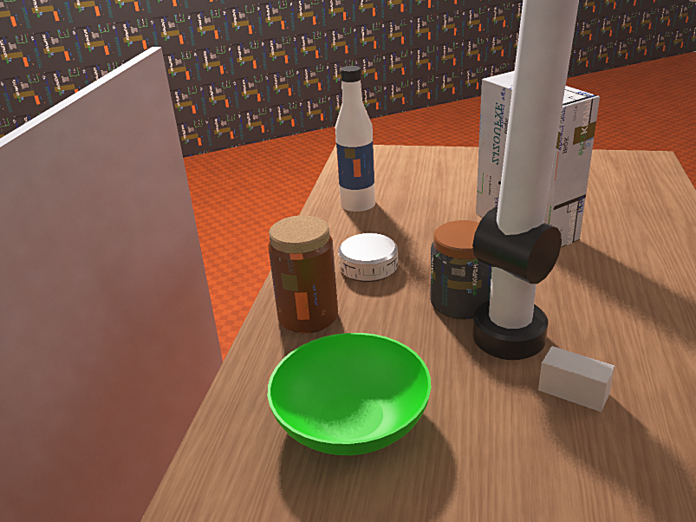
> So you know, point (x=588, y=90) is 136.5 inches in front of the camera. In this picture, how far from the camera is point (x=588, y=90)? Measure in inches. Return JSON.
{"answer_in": 136.5}
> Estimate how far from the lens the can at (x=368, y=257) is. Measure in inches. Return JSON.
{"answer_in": 30.6}
